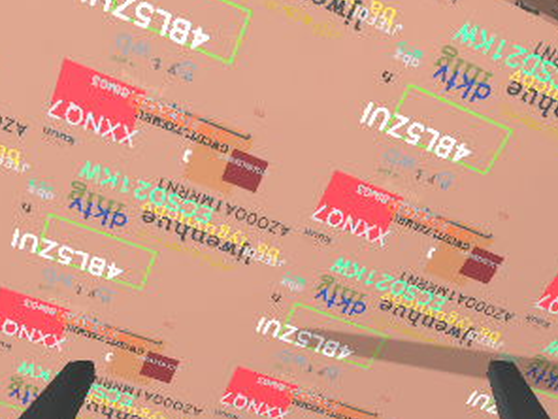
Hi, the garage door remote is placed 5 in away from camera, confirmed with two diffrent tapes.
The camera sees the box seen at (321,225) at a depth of 6 in.
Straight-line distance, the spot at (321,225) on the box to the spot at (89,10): 2 in.
